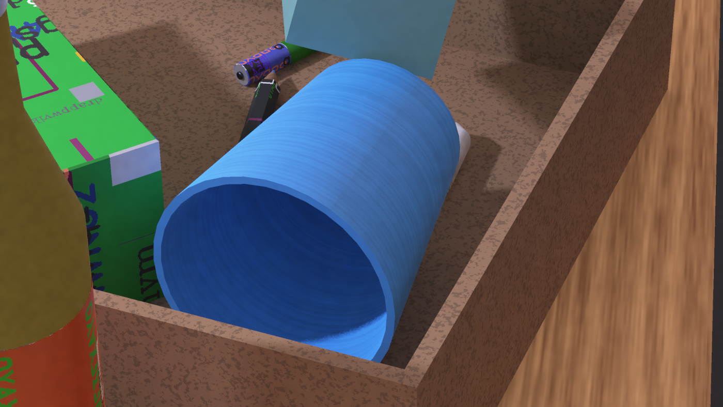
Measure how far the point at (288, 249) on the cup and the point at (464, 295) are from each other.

12.7 centimetres

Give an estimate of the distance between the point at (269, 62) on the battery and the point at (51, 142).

17.7 centimetres

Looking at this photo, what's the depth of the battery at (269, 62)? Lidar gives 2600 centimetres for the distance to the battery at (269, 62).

2600 centimetres can't be right. It looks like about 96.6 centimetres.

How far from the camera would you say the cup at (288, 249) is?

84.7 centimetres

